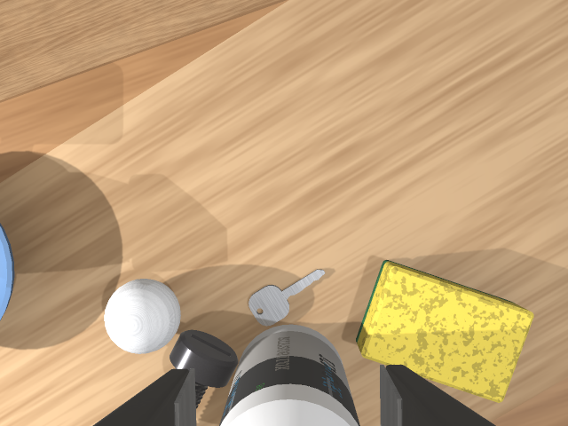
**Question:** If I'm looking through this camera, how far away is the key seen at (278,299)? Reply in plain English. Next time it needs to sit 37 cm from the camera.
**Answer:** The distance between the lens and the key seen at (278,299) is 31.5 cm.

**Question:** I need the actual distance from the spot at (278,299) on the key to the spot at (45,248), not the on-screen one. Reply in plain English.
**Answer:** The spot at (278,299) on the key and the spot at (45,248) are 14.8 cm apart.

